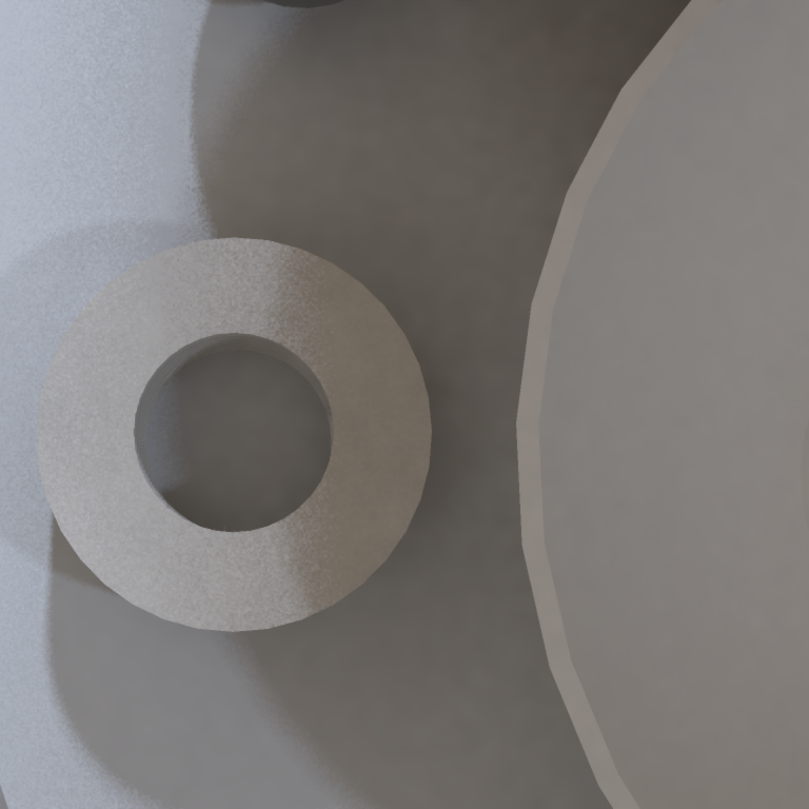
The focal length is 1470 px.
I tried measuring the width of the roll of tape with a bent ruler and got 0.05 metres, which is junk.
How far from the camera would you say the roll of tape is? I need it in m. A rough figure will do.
The camera is 0.24 metres from the roll of tape.
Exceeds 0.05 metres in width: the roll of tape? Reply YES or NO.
YES
